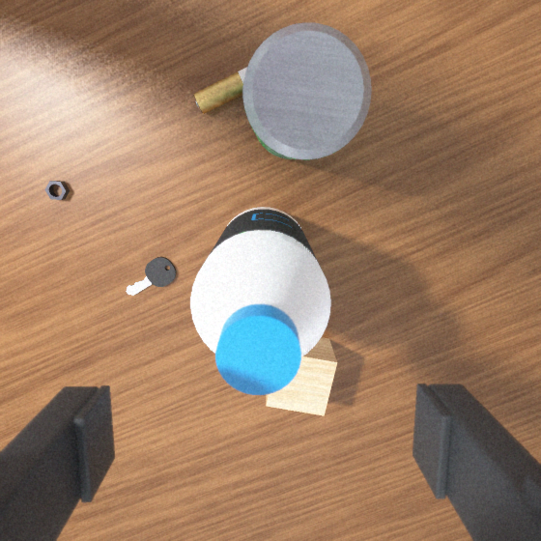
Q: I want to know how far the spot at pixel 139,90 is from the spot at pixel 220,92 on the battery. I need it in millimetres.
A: About 59 millimetres
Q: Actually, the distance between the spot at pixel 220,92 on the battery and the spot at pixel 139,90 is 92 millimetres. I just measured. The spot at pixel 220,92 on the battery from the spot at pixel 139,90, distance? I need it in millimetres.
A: 92 millimetres
